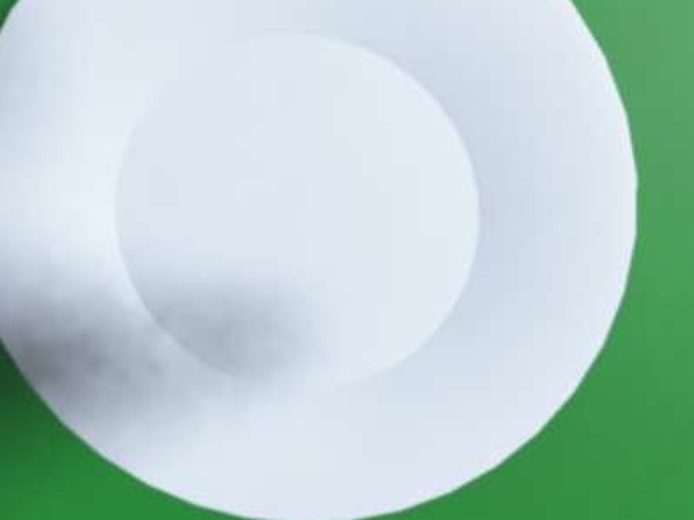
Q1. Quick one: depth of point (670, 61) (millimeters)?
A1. 217 mm.

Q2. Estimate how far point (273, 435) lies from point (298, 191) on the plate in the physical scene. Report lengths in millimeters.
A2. 75 mm.

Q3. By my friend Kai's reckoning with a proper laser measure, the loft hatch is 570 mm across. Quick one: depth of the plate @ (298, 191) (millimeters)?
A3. 227 mm.

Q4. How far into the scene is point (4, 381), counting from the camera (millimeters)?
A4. 252 mm.

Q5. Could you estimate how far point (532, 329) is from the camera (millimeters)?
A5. 228 mm.

